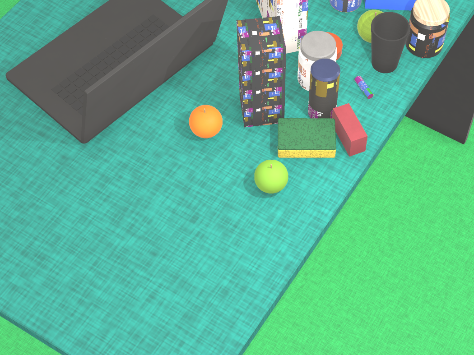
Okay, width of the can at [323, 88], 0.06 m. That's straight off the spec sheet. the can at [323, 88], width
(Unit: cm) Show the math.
True size ≈ 6.0 cm (from the question)
Answer: 6.0 cm
